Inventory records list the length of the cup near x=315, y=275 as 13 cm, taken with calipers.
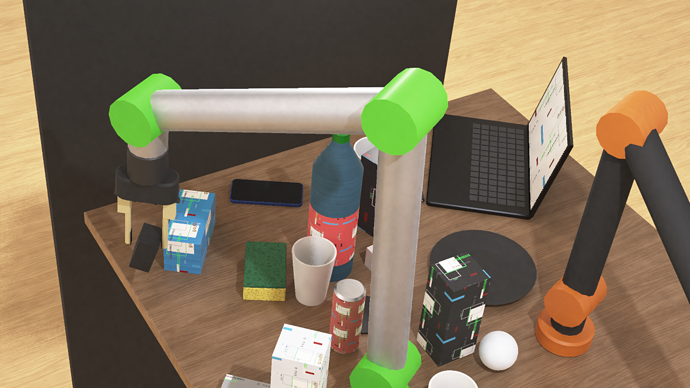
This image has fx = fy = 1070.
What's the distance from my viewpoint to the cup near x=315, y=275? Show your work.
Actual size ≈ 13.0 cm (from the question)
Edges: (301, 302), (318, 236)
Apparent size = √((318 − 301)² + (302 − 236)²) = 68 px
Depth = focal length × actual size ÷ apparent size = 1070 × 13.0 ÷ 68 = 204.6 cm
